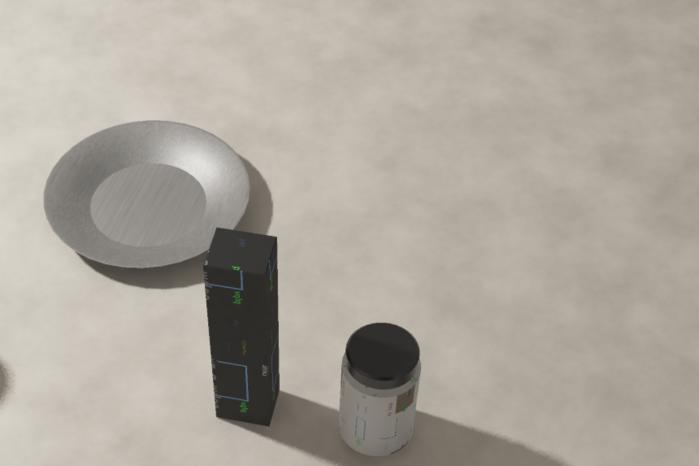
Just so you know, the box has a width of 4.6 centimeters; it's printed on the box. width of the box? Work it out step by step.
True size ≈ 4.6 cm (given)
Answer: 4.6 cm
